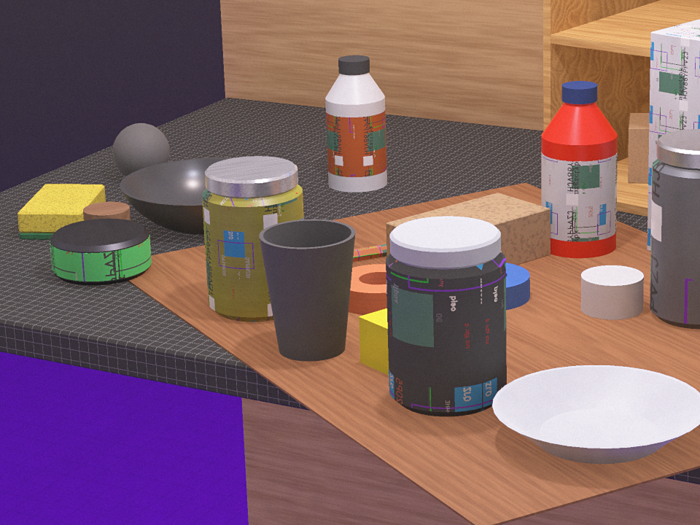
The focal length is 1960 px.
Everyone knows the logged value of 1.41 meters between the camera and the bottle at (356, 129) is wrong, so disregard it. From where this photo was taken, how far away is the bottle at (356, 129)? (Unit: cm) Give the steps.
Physical size ≈ 5.7 cm
Edges: (326, 124), (385, 122)
Apparent size = sqrt((385 - 326)^2 + (124 - 122)^2) = 59 px
Depth = focal length * physical size / apparent size = 1960 * 5.7 / 59 = 189.4 cm
